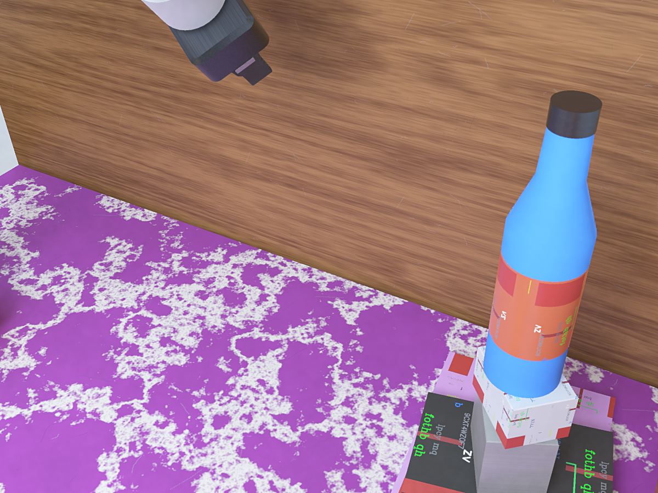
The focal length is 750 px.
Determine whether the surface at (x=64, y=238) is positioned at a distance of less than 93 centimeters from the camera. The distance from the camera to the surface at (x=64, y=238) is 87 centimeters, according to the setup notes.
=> Yes
